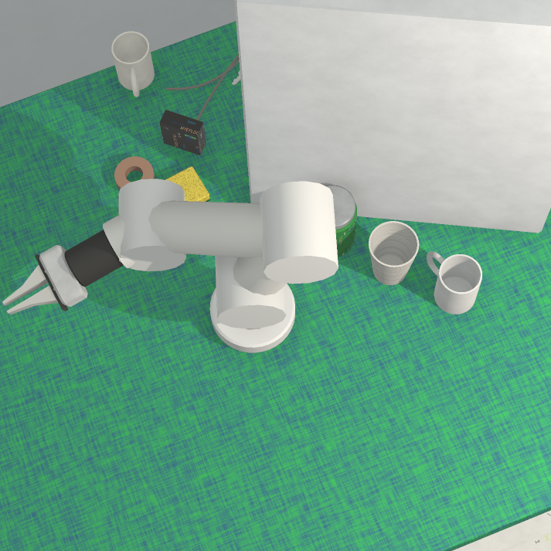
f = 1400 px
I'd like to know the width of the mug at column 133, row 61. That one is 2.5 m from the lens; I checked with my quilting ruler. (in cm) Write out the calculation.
Depth = 250.0 cm (your figure)
Opposite edges: (116, 67), (151, 59)
Size in the image = √((151 − 116)² + (67 − 59)²) = 36 px
Actual size = depth × size in the image / focal length = 250.0 × 36 / 1400 = 6.4 cm
